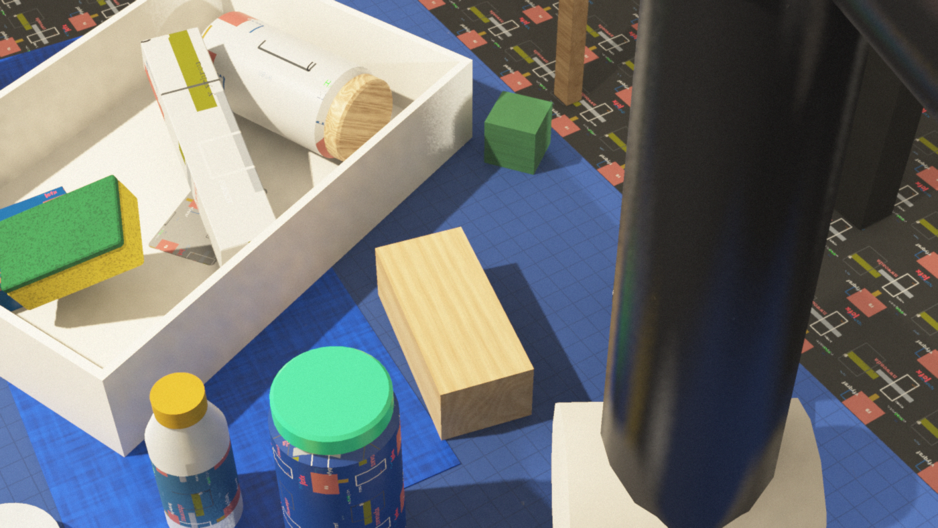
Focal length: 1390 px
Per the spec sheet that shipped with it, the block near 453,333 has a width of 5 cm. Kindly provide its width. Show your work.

True size: about 5.0 cm (from the question)
Answer: 5.0 cm
